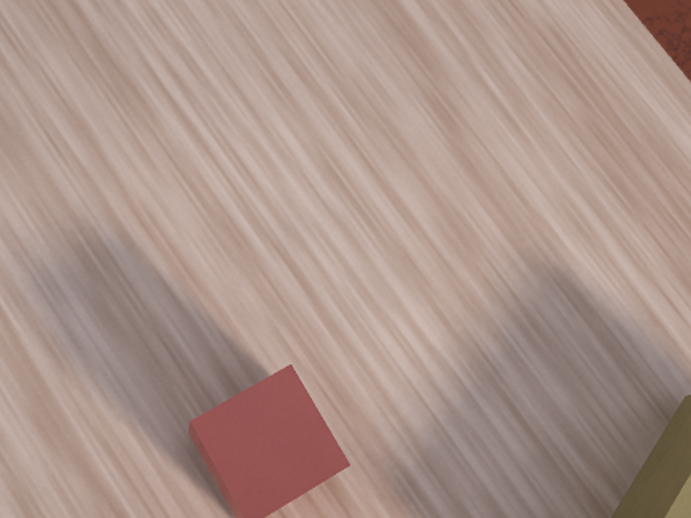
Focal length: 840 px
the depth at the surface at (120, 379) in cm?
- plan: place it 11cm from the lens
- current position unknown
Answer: 24
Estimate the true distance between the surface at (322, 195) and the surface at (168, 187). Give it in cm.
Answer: 4.9
